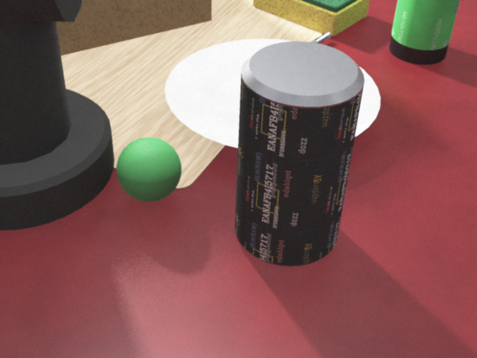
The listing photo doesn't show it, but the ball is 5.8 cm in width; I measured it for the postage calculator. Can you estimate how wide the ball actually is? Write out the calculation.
Real size = 5.8 cm (as stated)
No estimate is needed, so the answer is 5.8 cm.
